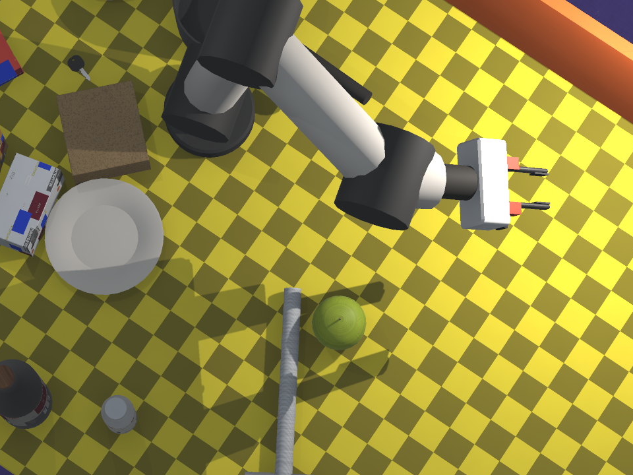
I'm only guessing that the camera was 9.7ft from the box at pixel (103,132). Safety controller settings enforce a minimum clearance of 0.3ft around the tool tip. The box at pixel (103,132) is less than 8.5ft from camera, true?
No.
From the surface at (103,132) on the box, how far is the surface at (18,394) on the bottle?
1.4ft.
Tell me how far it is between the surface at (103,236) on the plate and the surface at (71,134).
0.5ft.
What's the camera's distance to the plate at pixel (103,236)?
10.5ft.
